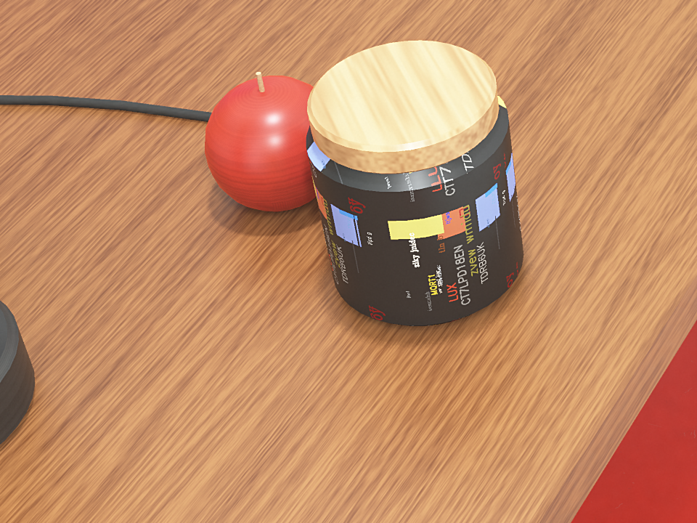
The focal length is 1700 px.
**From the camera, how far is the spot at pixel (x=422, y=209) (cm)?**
Roughly 71.1 cm from the viewpoint.

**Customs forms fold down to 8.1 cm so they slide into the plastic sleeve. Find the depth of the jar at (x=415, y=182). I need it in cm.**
Roughly 70.5 cm.

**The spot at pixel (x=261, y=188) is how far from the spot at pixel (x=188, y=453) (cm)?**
approx 14.8 cm

